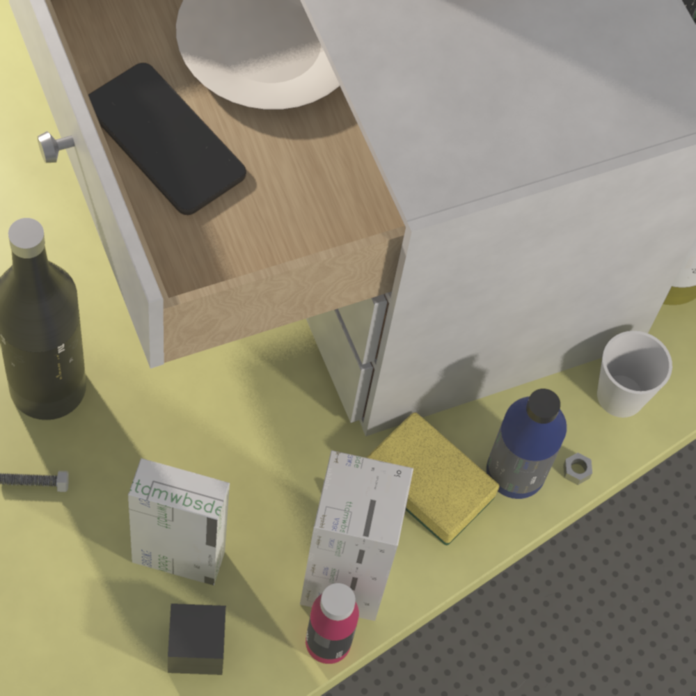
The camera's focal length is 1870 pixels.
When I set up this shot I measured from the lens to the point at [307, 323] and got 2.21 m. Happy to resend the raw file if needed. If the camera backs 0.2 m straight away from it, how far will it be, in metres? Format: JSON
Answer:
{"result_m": 2.41}
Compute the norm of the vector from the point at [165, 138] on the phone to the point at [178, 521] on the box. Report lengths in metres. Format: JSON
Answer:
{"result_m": 0.39}
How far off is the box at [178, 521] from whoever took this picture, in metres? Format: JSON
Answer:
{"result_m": 1.91}
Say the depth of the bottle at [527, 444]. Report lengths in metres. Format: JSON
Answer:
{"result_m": 2.01}
